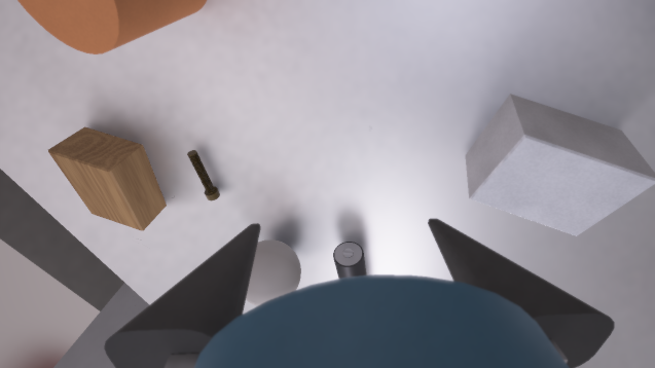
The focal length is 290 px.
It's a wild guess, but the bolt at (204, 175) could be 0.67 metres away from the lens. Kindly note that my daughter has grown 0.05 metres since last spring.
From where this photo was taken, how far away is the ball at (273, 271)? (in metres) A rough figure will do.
0.2

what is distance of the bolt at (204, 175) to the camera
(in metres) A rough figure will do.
0.19

